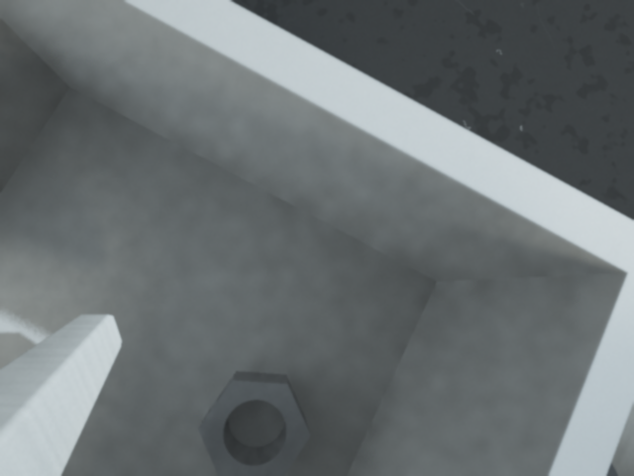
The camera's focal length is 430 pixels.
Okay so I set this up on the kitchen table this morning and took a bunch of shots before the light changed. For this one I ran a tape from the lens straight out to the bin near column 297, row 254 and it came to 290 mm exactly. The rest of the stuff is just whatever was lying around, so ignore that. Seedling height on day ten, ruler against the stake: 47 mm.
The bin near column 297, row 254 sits 290 mm from the camera.
